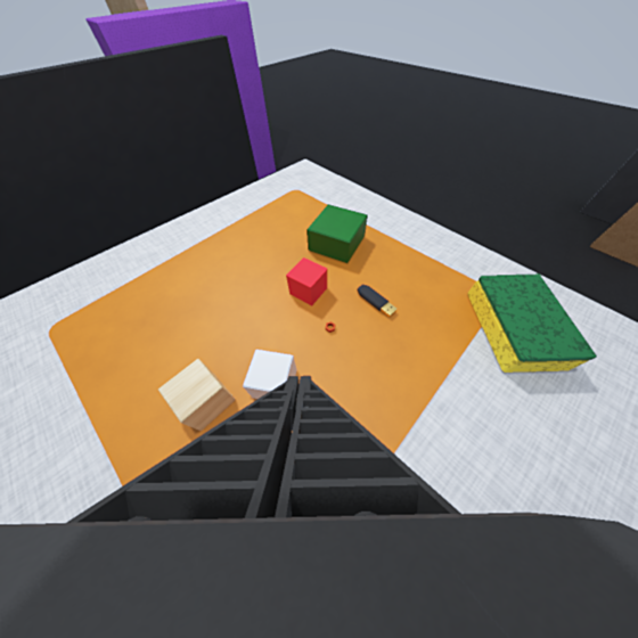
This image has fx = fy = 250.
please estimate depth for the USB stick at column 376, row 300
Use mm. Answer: 263 mm.
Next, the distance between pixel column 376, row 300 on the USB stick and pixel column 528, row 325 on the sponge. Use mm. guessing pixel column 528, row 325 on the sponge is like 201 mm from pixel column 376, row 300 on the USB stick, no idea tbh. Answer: 134 mm.
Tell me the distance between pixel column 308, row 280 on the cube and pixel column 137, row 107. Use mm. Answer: 470 mm.
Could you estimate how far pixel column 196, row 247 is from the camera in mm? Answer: 330 mm.
